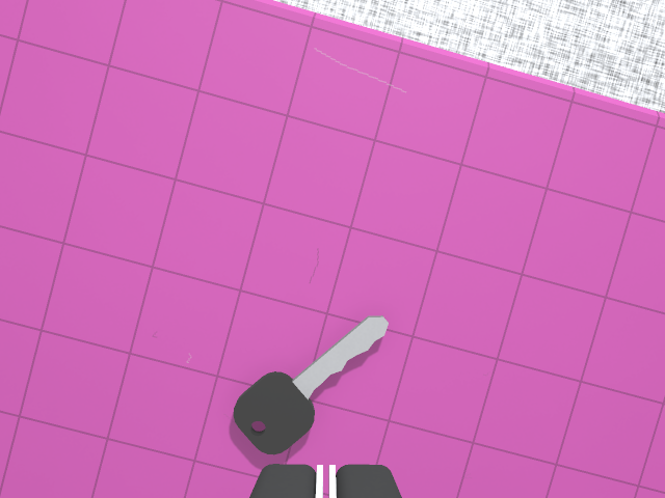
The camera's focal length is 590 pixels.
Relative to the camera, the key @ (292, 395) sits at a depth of 15.5 centimeters.
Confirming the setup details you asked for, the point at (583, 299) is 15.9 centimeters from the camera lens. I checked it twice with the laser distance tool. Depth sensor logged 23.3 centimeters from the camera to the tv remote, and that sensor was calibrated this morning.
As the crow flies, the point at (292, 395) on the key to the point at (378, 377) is 2.3 centimeters.
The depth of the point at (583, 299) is 15.9 centimeters.
